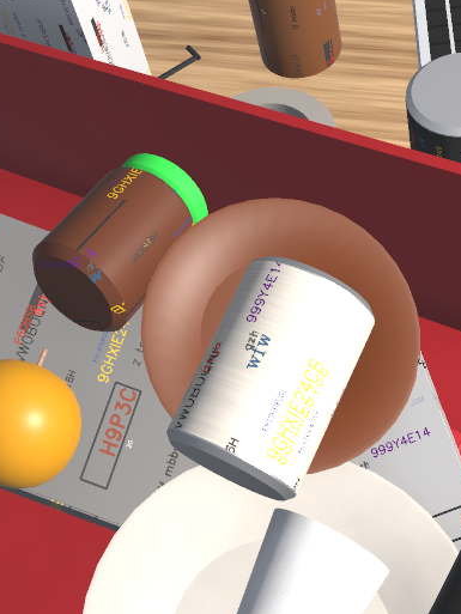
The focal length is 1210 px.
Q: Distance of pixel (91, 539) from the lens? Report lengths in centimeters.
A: 77.8 cm.
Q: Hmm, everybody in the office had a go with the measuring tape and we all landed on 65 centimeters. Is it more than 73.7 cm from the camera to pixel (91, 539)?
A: No.
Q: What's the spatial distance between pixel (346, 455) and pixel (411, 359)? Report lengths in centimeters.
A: 5.6 cm.
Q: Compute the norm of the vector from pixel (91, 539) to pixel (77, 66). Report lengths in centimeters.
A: 25.5 cm.
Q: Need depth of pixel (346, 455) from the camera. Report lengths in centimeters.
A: 57.2 cm.
